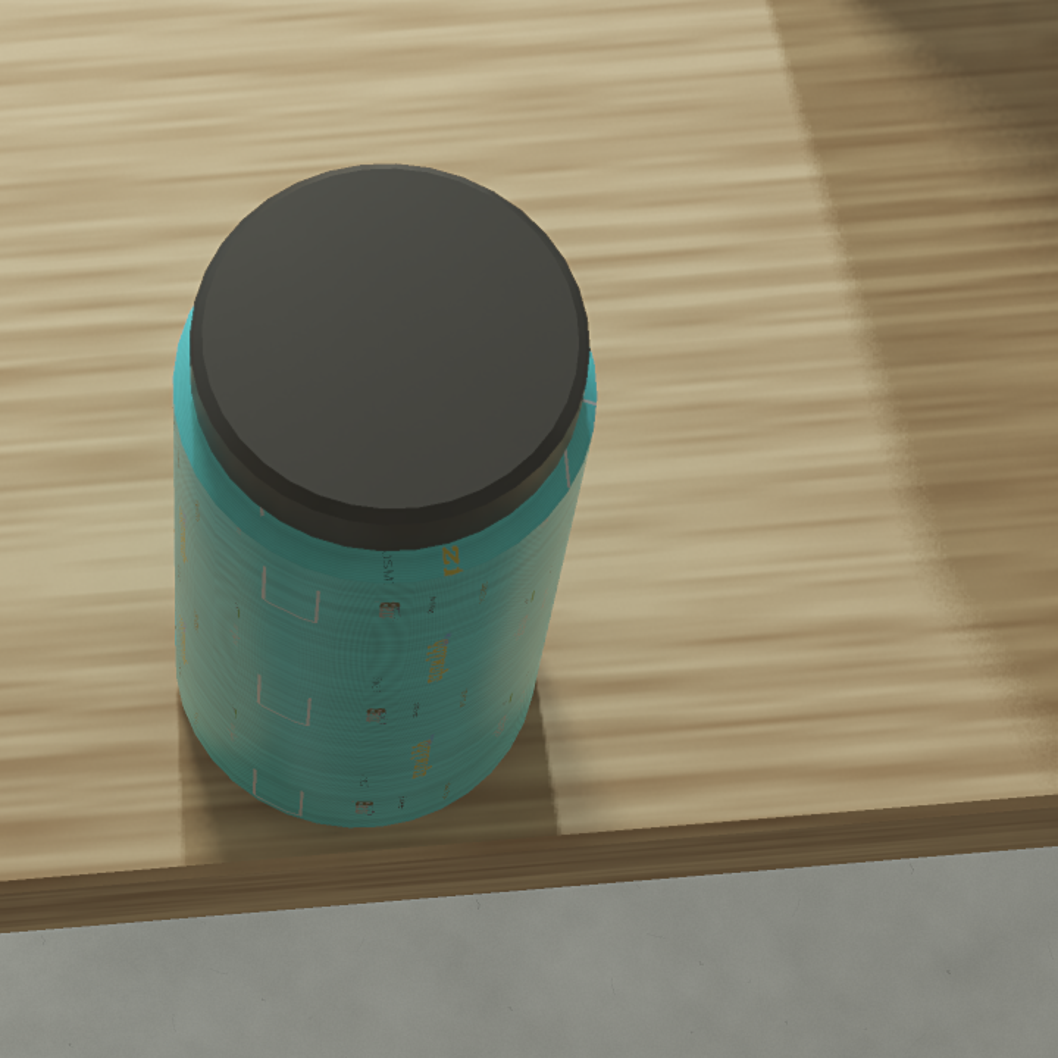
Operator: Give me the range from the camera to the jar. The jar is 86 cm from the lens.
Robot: 86 cm
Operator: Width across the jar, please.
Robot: 9.5 cm
